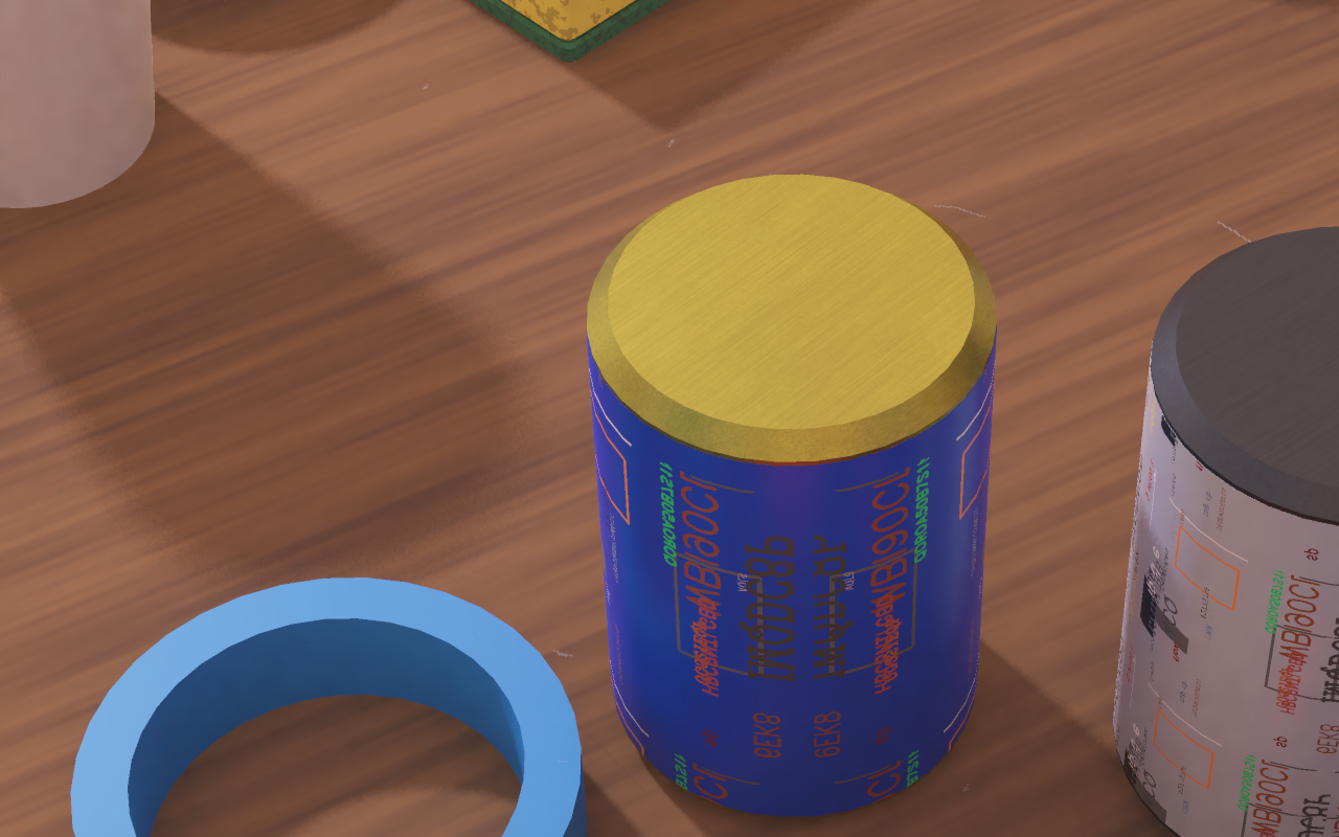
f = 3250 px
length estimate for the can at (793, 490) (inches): 5
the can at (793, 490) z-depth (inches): 22
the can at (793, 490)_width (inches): 3
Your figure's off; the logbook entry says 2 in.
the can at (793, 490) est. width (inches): 2
